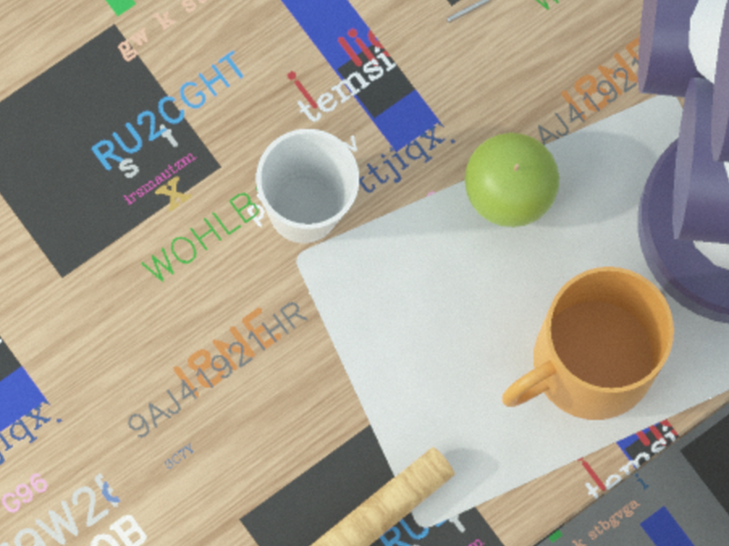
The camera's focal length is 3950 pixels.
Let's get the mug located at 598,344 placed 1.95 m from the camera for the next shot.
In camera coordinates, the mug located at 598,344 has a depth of 2.74 m.
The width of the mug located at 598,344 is 0.08 m.
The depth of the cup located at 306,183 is 2.75 m.
